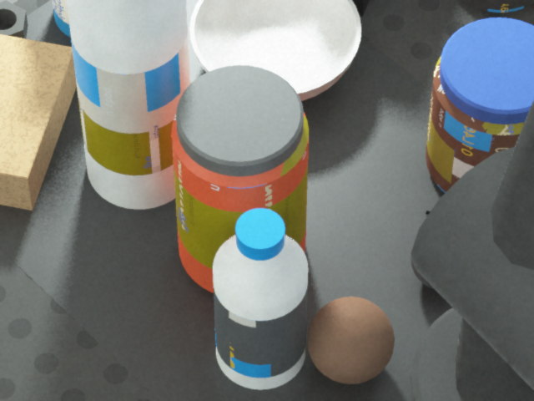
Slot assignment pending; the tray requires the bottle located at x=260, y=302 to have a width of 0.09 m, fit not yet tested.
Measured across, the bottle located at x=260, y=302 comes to 0.06 m.
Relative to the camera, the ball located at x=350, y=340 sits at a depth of 1.31 m.
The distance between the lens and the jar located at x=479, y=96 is 1.35 m.
